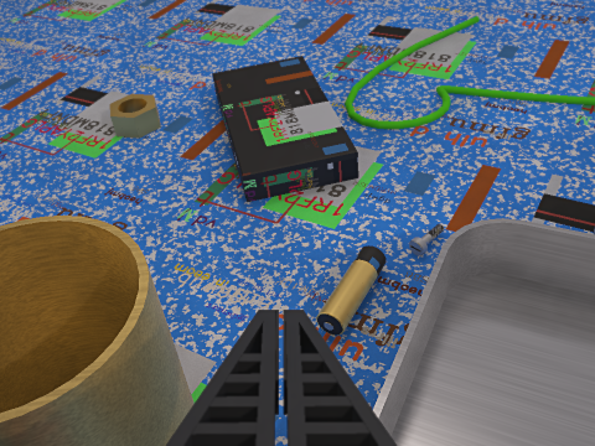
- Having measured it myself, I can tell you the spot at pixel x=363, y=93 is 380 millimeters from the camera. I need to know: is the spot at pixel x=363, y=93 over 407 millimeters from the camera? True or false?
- False
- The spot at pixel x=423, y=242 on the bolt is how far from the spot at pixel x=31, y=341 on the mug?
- 155 millimeters
